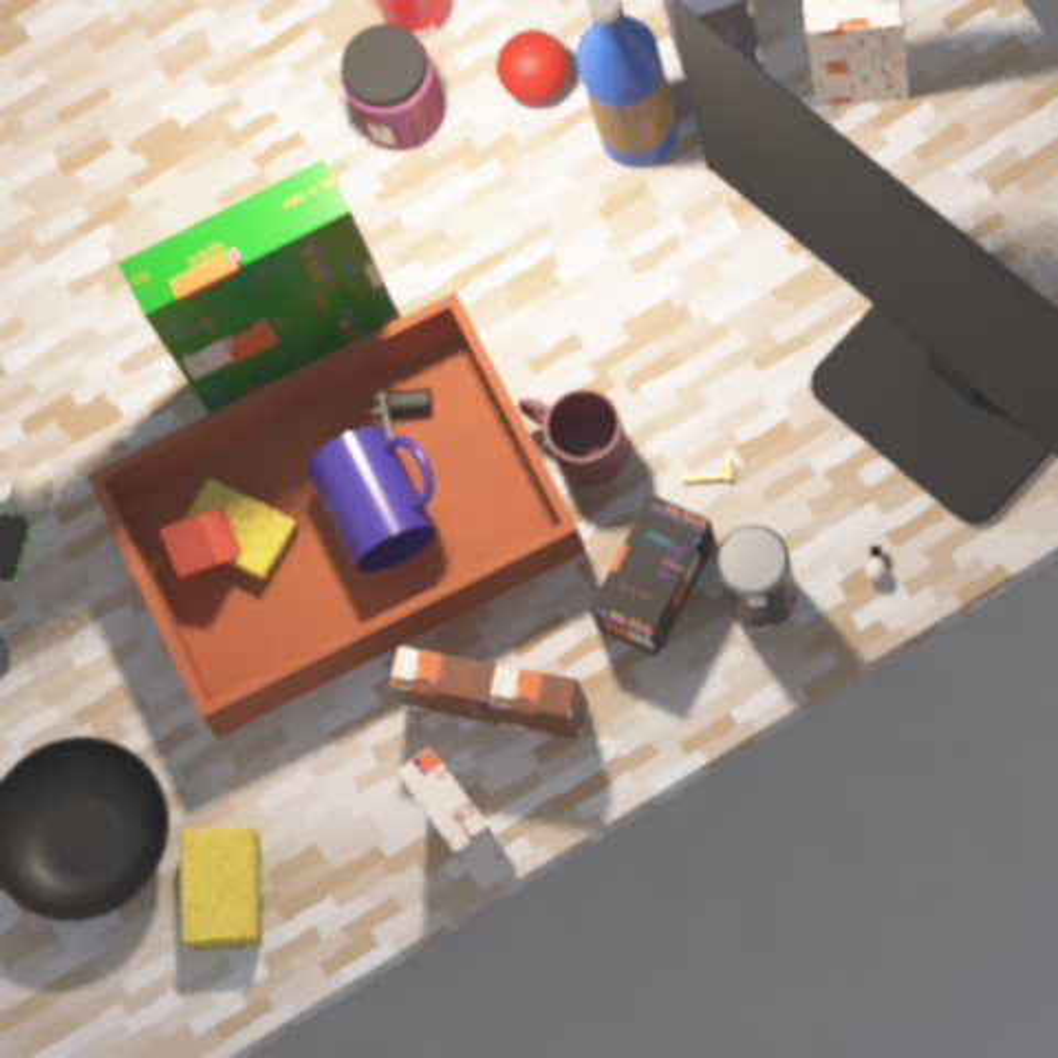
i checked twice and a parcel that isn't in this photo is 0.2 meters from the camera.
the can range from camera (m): 3.4
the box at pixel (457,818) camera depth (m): 3.3
